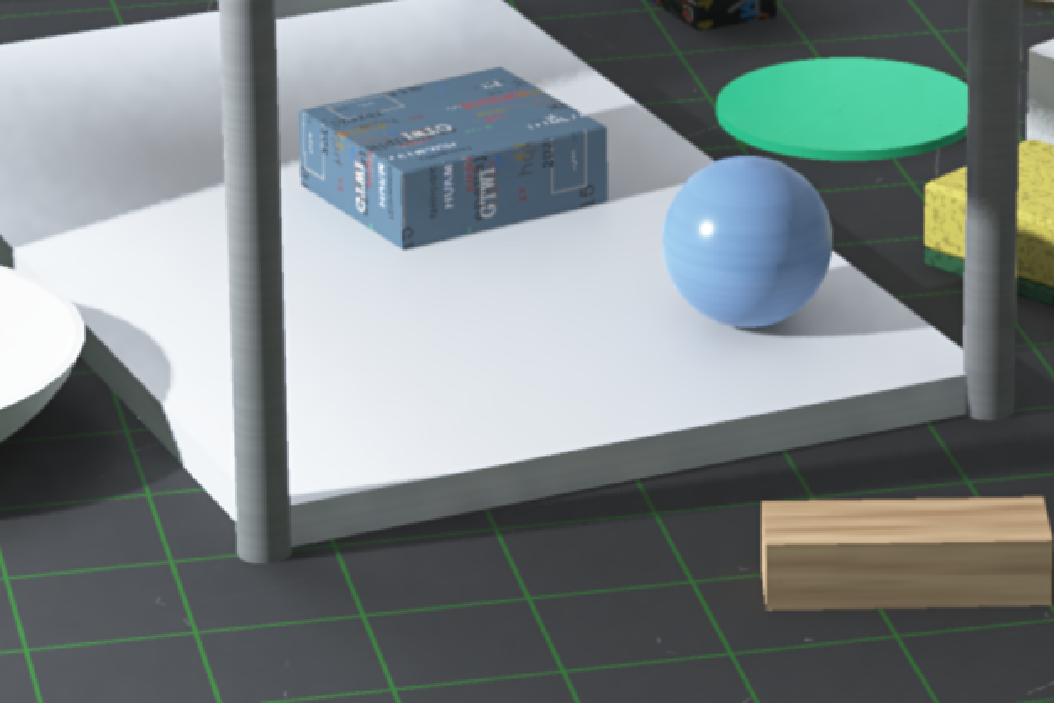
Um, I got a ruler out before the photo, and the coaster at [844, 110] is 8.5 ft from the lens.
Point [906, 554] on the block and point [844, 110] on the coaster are 1.7 ft apart.
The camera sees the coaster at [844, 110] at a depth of 8.5 ft.
